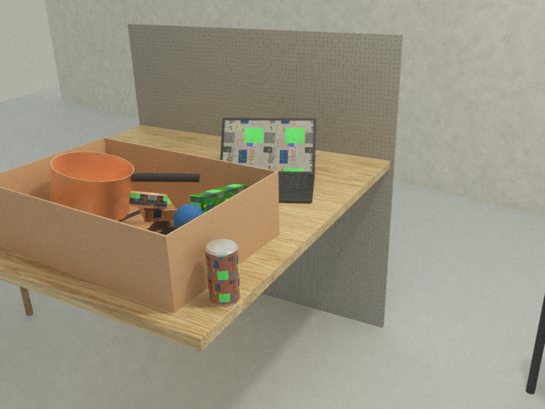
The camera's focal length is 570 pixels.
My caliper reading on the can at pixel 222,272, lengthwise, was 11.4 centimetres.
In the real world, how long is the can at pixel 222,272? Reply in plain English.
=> Based on your figure, 11.4 centimetres.
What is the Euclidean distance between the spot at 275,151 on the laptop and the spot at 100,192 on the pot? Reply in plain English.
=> Straight line: 55.1 centimetres.
